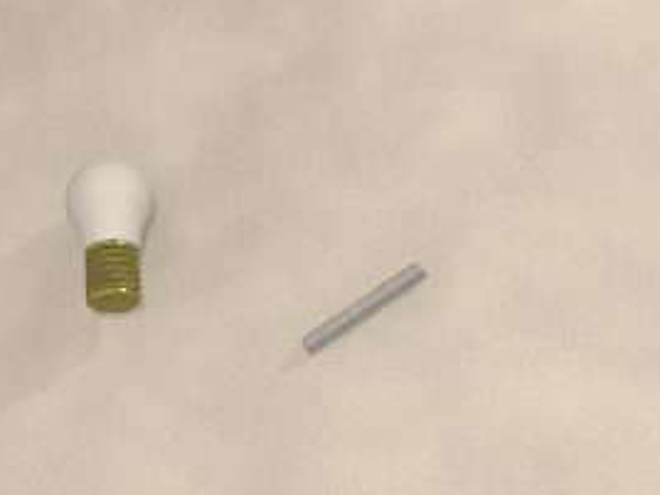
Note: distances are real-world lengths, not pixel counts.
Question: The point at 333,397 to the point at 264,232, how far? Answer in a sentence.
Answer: A string stretched from the point at 333,397 to the point at 264,232 would measure 1.8 inches.

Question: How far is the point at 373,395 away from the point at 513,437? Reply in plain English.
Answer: Straight-line distance, the point at 373,395 to the point at 513,437: 1.2 inches.

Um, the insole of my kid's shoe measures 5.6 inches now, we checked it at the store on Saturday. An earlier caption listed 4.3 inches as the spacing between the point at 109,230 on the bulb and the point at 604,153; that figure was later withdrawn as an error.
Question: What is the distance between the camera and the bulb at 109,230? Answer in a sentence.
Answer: The bulb at 109,230 has a depth from the camera of 9.9 inches.

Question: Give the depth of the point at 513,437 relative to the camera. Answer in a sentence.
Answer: The distance between the lens and the point at 513,437 is 9.1 inches.

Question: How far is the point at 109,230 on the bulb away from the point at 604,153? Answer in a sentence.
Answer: Measured in 3D, the distance from the point at 109,230 on the bulb to the point at 604,153 is 4.7 inches.

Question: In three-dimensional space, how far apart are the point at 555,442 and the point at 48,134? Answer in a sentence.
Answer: Measured point to point, the point at 555,442 and the point at 48,134 are 6.3 inches apart.

